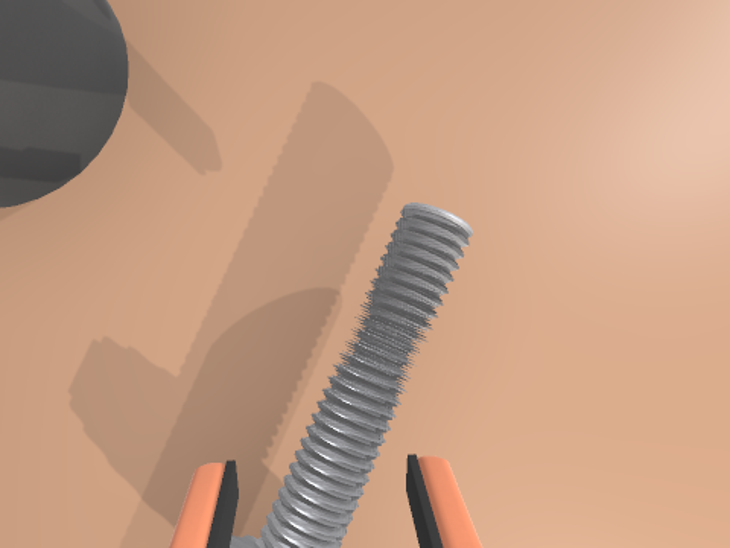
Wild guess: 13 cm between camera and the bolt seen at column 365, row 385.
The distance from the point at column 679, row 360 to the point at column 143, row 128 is 18.1 cm.
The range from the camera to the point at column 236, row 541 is 13.2 cm.
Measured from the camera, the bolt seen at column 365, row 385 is 11.7 cm away.
